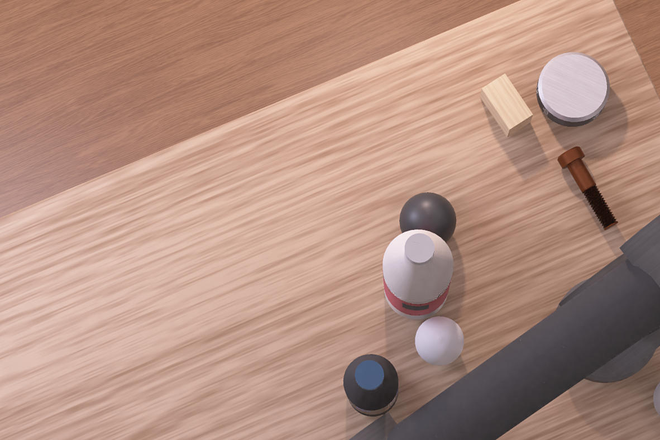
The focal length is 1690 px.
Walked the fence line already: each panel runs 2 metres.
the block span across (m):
0.04
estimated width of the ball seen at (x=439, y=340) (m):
0.06
